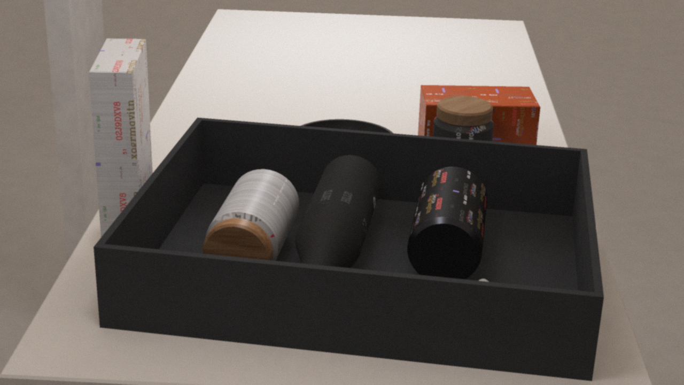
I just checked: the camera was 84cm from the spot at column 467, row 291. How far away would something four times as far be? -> 336cm
